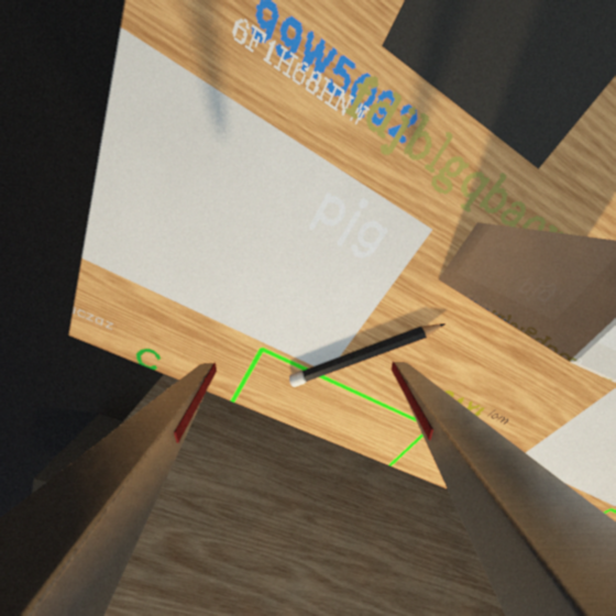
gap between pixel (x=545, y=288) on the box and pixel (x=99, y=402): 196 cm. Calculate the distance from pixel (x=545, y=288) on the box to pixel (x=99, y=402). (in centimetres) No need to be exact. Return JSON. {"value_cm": 196}
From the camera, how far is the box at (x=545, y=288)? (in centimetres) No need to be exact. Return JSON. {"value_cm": 11}
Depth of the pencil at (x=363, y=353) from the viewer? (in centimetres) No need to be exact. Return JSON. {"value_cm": 21}
